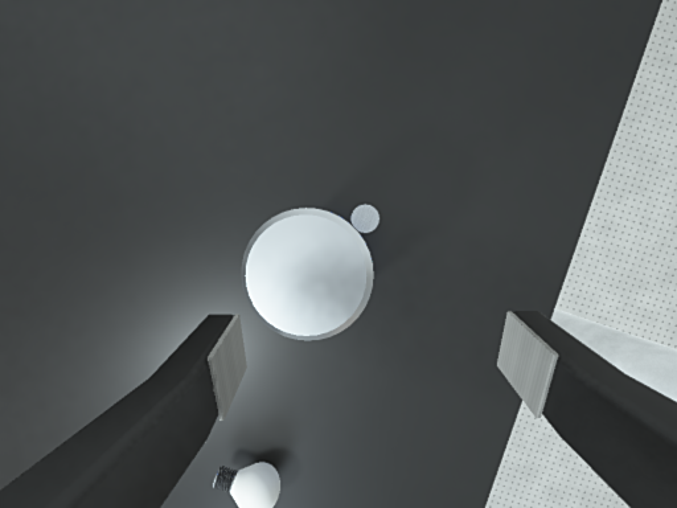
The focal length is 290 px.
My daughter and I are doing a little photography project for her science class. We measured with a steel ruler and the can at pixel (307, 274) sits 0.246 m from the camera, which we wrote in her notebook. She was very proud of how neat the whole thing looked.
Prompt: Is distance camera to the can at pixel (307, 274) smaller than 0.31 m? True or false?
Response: true

